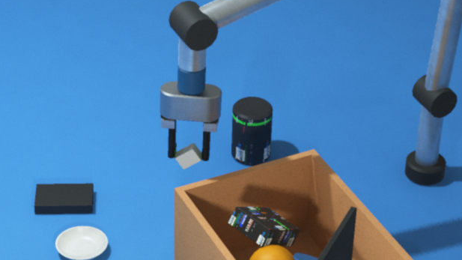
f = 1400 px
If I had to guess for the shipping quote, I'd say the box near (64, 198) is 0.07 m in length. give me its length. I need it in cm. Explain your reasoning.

Distance ≈ 247.2 cm
Opposite edges: (35, 198), (93, 198)
Apparent size = 93 - 35 = 58 px
True size = distance * apparent size / focal length = 247.2 * 58 / 1400 = 10.2 cm
